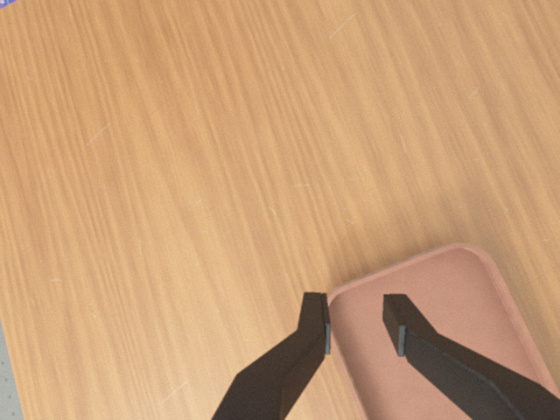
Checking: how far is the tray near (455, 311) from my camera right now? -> 167 mm
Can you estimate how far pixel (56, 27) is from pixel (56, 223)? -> 121 mm
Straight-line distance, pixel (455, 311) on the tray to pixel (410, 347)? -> 74 mm
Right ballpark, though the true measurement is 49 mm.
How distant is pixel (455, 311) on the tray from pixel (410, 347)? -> 49 mm
